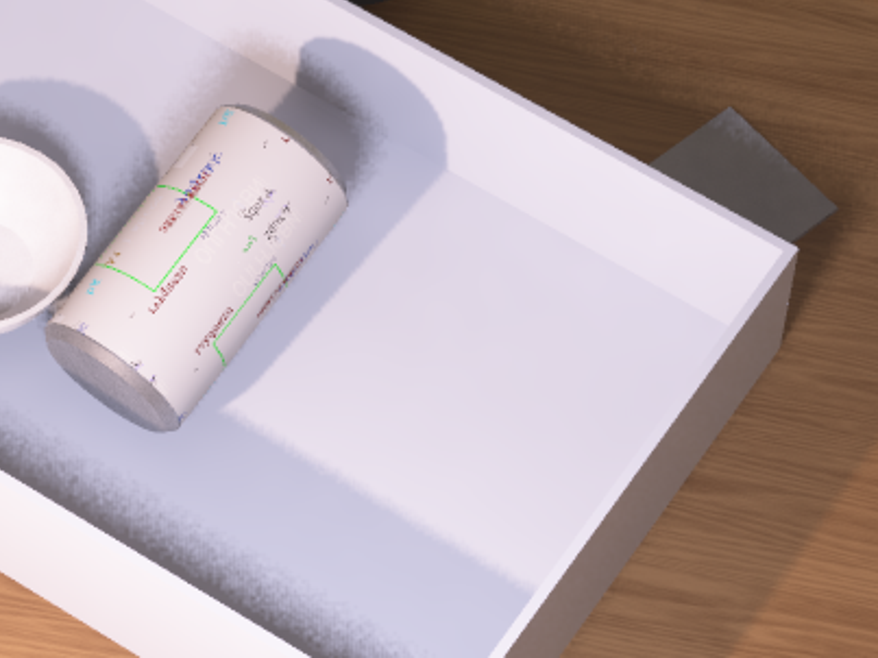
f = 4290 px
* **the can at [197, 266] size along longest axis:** 0.13 m
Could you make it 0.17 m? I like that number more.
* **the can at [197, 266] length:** 0.13 m
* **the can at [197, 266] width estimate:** 0.06 m
